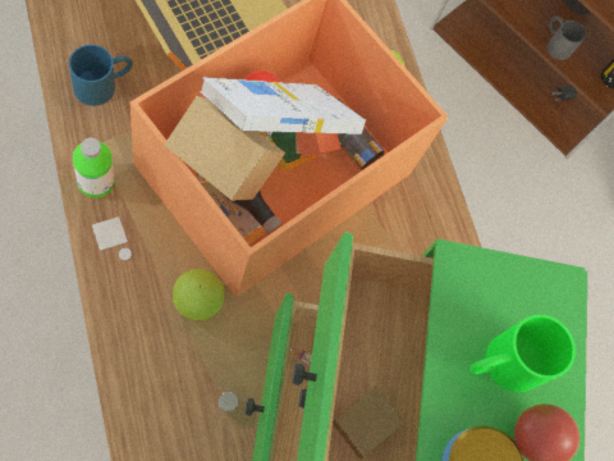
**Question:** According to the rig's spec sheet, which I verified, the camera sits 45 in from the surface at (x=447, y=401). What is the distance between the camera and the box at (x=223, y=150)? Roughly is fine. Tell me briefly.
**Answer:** The box at (x=223, y=150) has a depth from the camera of 57 in.

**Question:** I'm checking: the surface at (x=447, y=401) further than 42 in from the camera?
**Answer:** Yes.

